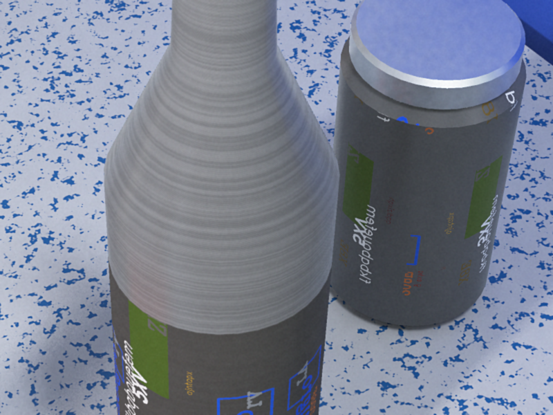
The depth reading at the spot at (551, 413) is 67 cm.
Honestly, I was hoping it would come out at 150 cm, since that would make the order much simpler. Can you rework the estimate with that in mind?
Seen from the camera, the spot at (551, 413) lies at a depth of 67 cm.
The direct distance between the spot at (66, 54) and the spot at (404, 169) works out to 27 cm.
